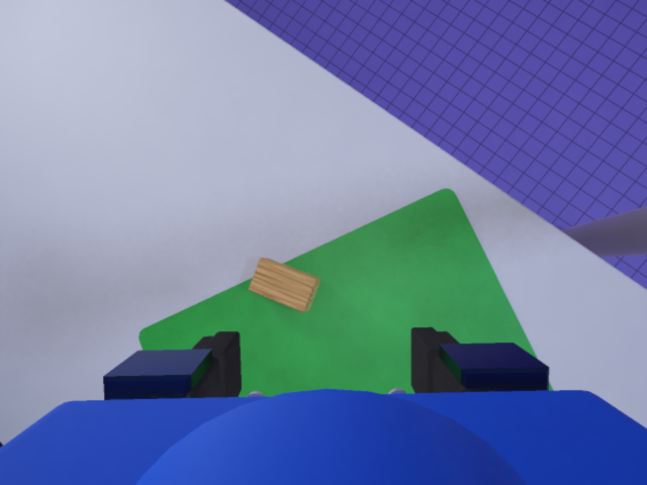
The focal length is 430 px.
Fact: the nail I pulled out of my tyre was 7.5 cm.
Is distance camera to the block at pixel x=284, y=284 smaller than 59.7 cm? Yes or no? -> Yes
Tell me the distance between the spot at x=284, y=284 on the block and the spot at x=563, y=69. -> It's about 123.9 cm.
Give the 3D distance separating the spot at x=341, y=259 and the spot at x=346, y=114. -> About 16.4 cm.
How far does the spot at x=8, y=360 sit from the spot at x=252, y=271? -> Close to 35.4 cm.
